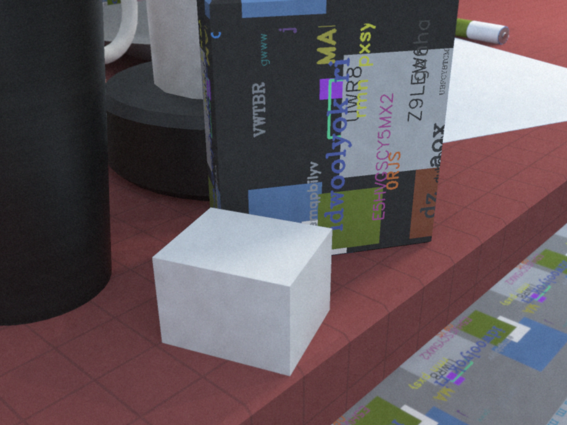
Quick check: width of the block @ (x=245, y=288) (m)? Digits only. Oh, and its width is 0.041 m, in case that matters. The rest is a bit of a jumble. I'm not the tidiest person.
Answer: 0.041
